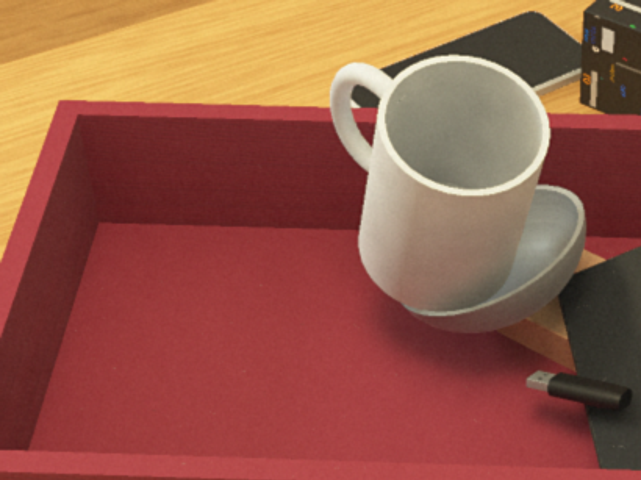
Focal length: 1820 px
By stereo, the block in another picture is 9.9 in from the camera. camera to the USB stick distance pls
roughly 33.2 in
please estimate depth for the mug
roughly 34.6 in
